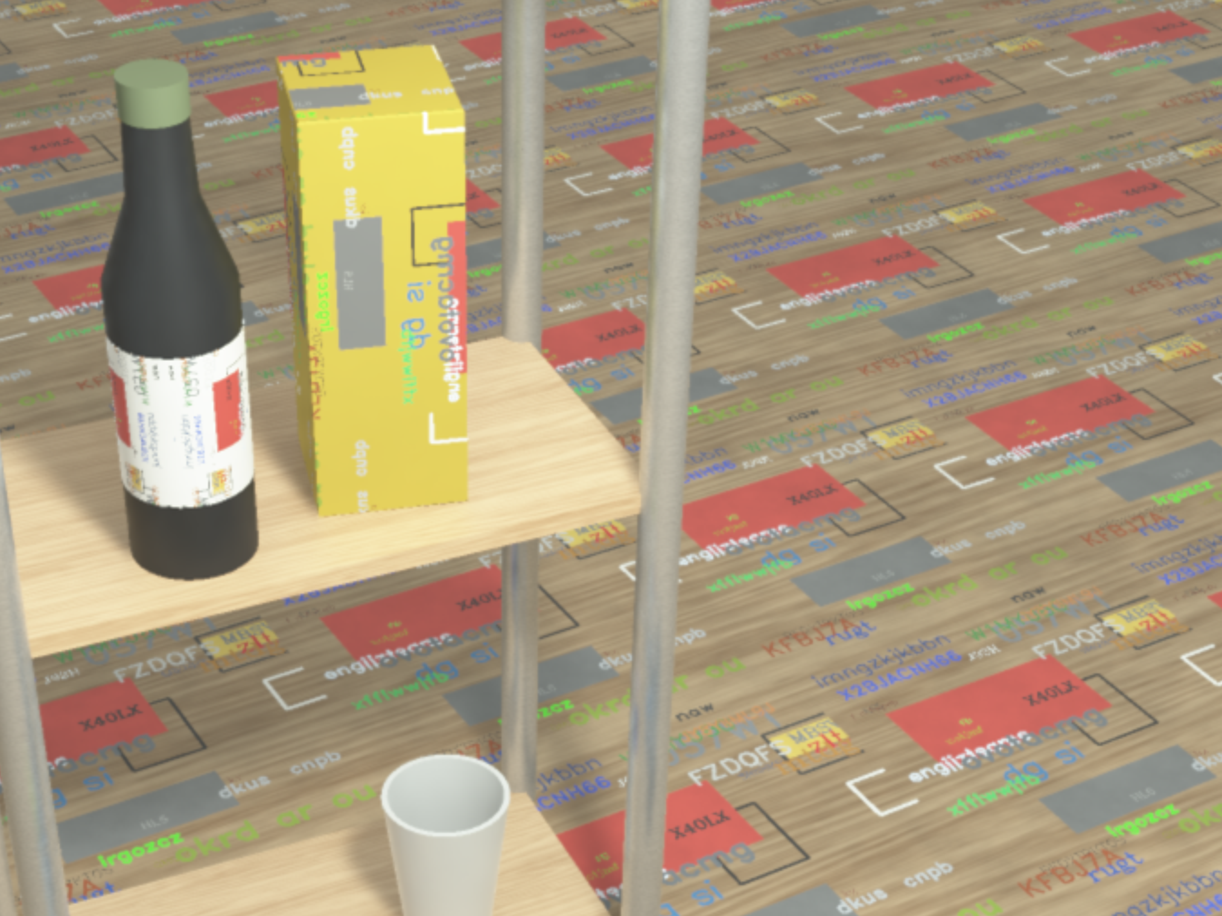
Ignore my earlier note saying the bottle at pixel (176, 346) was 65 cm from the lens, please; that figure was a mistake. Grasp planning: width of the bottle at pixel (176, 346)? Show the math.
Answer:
Distance from the camera ≈ 105.6 cm
Edges: (106, 327), (241, 312)
Size in the image = sqrt((241 - 106)^2 + (327 - 312)^2) = 136 px
Focal length ≈ 2450 px
Actual size = distance from the camera * size in the image / focal length = 105.6 * 136 / 2450 = 5.9 cm
